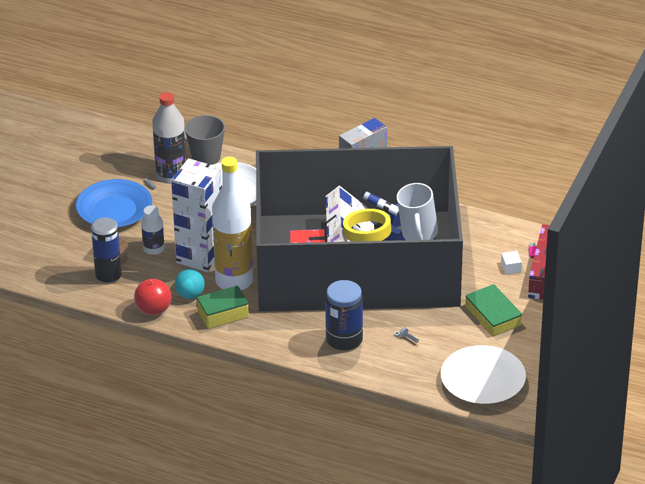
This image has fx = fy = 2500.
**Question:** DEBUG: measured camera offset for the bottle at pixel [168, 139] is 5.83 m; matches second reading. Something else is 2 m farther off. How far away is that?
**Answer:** 7.83 m

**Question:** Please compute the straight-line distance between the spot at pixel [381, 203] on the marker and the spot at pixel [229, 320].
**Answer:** 0.47 m

